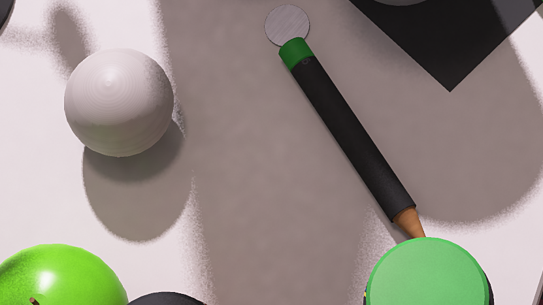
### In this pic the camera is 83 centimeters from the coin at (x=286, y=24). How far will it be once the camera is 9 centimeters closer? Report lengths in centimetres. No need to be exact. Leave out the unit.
74

